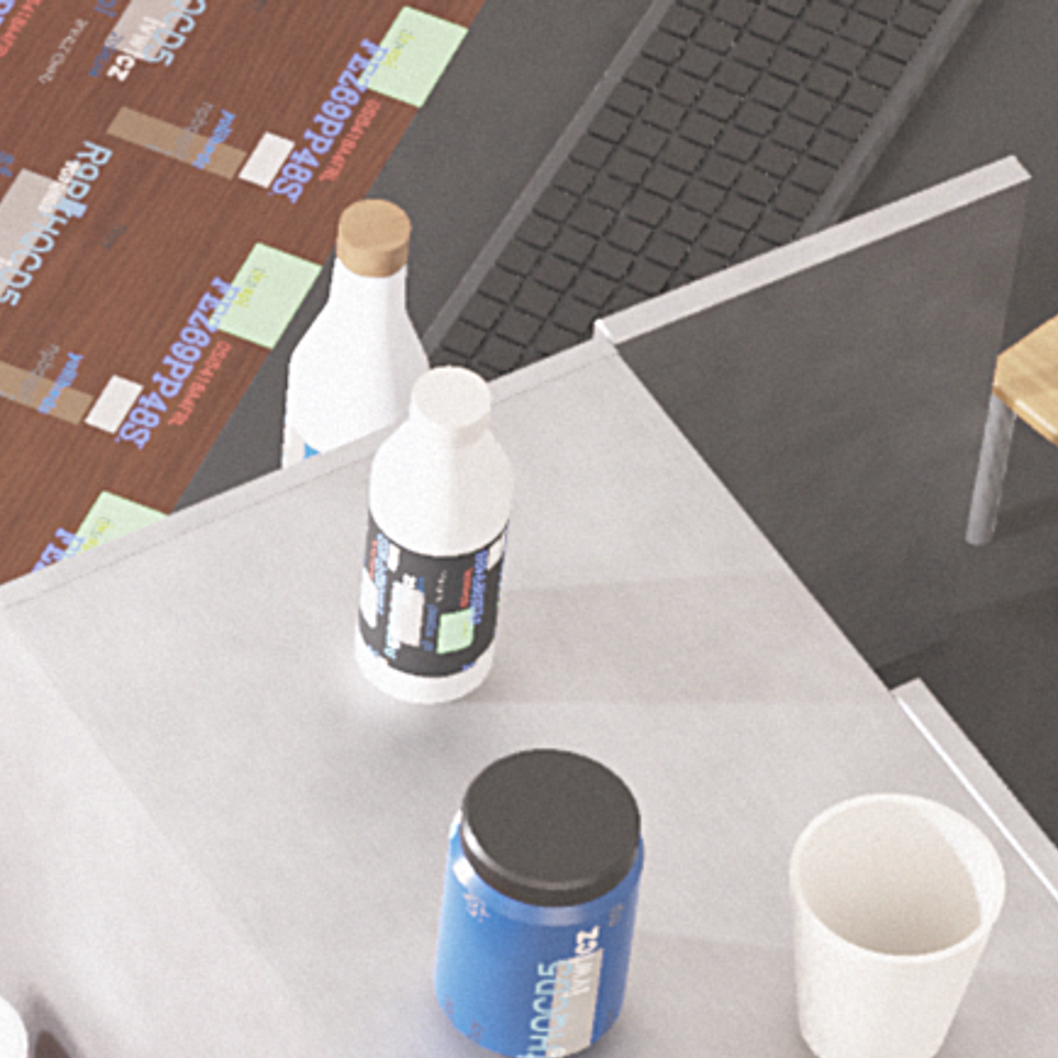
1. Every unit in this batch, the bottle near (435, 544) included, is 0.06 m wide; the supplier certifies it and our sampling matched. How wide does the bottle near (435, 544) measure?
0.06 m.
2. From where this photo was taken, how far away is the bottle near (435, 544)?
3.86 m.
